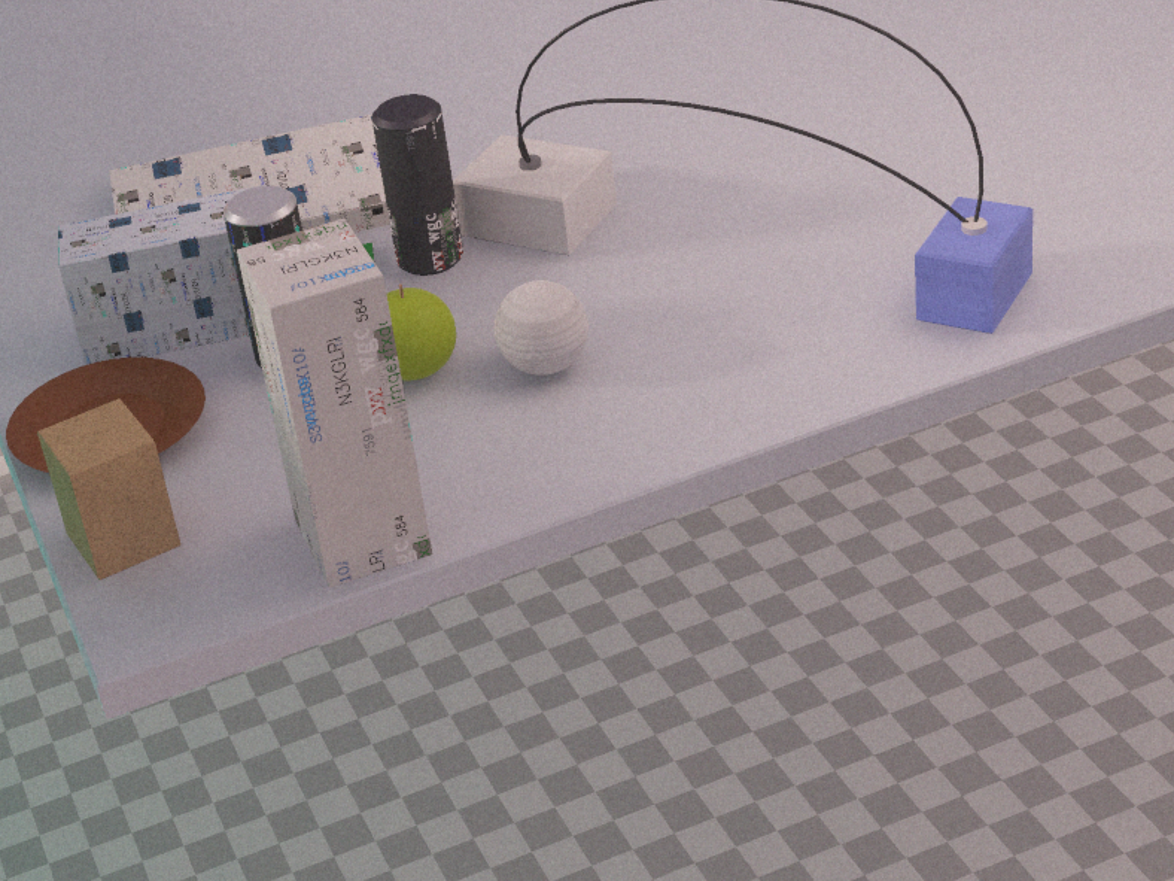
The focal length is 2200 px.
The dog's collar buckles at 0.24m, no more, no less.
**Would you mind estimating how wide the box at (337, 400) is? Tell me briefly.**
Somewhere near 0.08m.

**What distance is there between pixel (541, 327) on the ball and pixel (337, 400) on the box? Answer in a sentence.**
They're about 0.24m apart.

